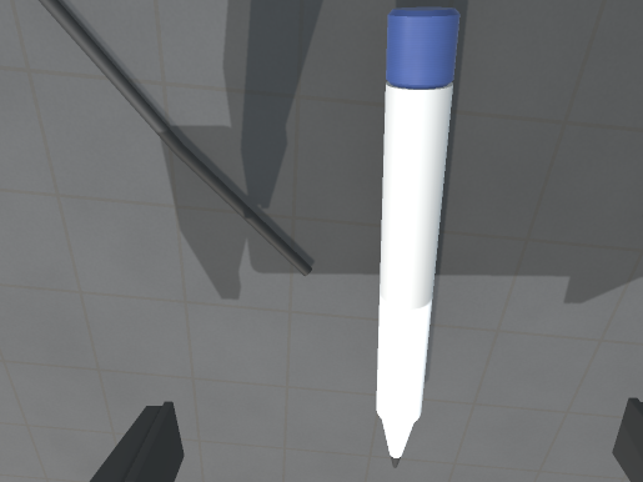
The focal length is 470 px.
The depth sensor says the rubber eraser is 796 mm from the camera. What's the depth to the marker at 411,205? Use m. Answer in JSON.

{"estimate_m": 0.109}

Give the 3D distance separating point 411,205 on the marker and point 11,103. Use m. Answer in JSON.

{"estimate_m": 0.101}

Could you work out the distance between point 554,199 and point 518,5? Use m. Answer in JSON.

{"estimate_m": 0.048}

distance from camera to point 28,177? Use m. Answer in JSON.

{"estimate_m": 0.13}

